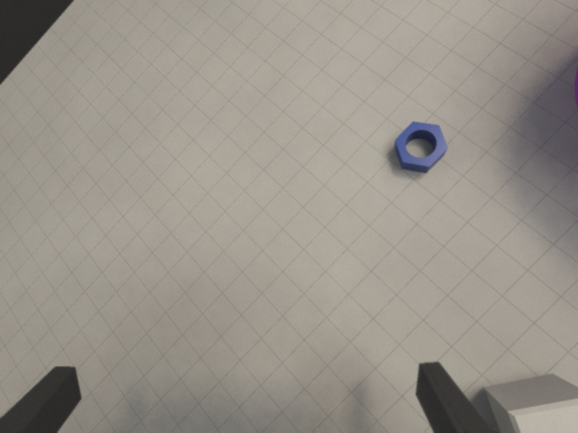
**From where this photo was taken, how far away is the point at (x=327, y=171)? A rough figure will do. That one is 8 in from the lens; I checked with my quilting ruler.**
8 in

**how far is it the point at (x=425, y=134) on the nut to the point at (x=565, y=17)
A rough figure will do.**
~4 in

